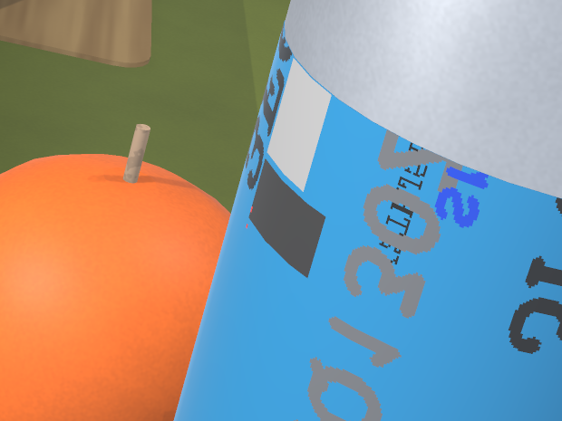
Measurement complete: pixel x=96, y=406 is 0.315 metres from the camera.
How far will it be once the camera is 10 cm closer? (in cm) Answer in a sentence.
It works out to 21.5 cm.
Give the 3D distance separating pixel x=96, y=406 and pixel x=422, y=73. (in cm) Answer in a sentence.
A string stretched from pixel x=96, y=406 to pixel x=422, y=73 would measure 11.6 cm.
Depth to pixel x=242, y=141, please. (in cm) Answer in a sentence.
The distance between the lens and pixel x=242, y=141 is 52 cm.
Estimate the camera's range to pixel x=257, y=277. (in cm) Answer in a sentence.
Pixel x=257, y=277 has a depth from the camera of 24.4 cm.
